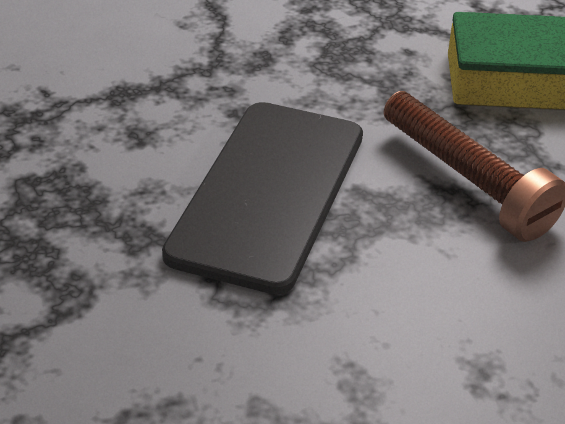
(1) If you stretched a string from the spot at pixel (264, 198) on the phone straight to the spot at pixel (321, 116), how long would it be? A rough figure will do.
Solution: 8 cm.
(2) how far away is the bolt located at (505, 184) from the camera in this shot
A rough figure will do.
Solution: 62 cm.
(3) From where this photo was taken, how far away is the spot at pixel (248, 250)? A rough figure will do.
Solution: 60 cm.
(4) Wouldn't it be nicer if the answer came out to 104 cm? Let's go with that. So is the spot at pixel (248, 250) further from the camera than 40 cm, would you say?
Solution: Yes.
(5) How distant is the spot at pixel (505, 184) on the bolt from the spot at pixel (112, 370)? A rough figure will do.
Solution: 22 cm.
